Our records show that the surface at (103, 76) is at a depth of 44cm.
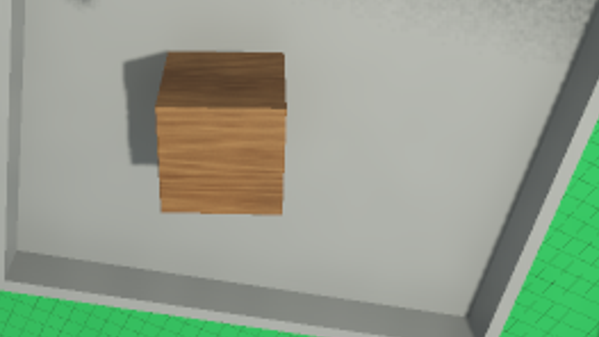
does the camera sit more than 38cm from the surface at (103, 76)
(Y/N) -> Y
